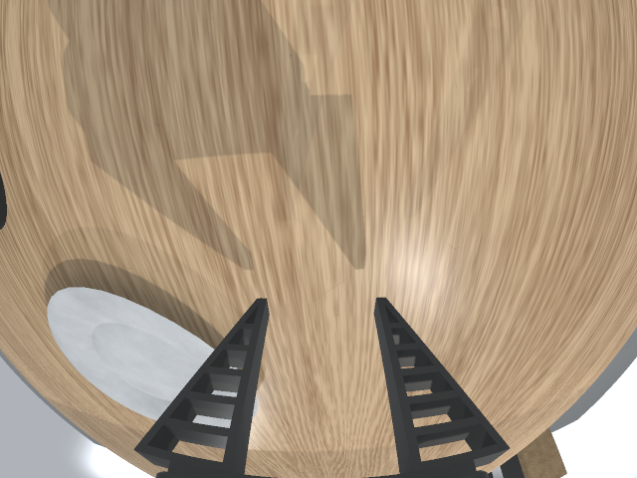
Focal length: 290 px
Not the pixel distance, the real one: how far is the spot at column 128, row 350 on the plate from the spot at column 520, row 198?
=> 0.3 m
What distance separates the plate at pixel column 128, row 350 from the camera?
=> 0.194 m
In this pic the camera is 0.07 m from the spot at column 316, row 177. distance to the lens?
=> 0.07 m
